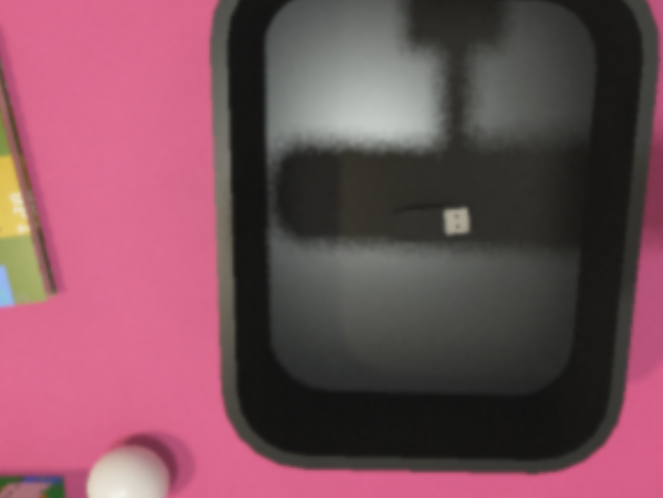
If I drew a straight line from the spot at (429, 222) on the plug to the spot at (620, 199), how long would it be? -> 0.099 meters
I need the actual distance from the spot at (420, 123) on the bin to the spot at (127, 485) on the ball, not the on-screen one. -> 0.23 meters
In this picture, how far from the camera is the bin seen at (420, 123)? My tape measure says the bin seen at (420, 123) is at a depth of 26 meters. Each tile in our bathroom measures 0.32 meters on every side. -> 26 meters can't be right. It looks like about 0.393 meters.
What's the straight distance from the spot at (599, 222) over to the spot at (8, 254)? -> 0.287 meters
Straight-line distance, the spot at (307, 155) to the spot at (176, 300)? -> 0.102 meters
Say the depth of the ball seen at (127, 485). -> 0.405 meters
